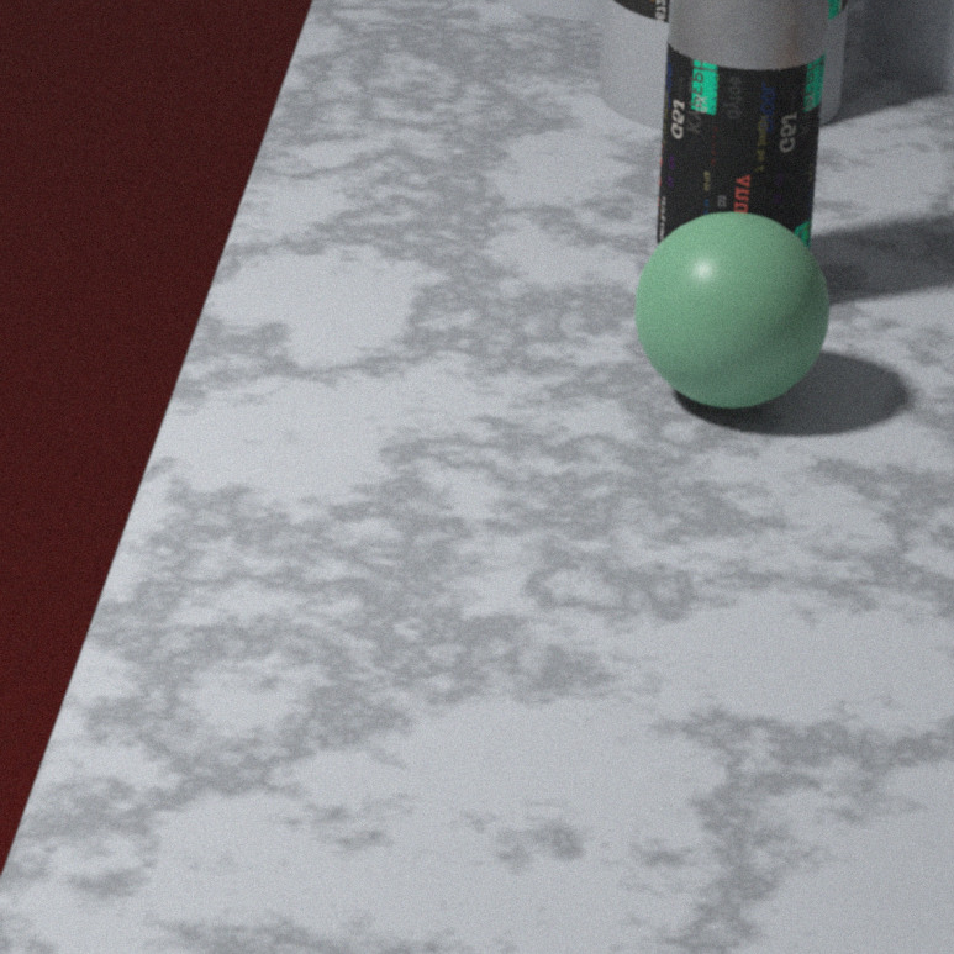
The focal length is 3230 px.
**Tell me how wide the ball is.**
roughly 0.055 meters

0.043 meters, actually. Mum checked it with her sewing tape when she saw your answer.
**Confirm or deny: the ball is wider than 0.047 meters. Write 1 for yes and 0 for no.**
0

